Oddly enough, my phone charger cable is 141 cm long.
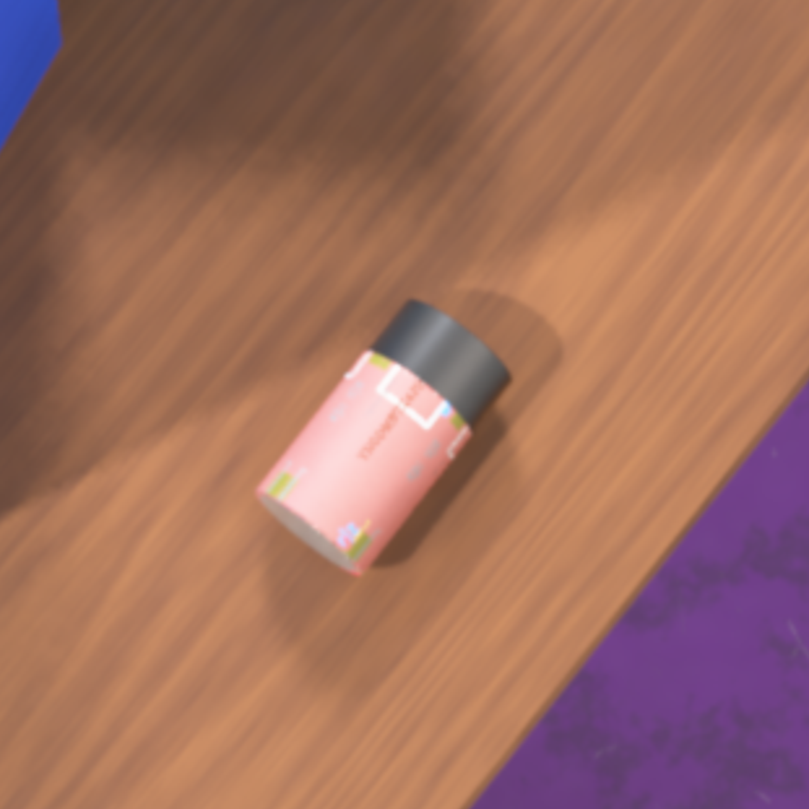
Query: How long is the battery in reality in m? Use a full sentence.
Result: The true length of the battery, not its pixel size, is 0.064 meters.
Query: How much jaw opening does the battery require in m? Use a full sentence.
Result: Edge to edge, the battery spans 0.031 meters.
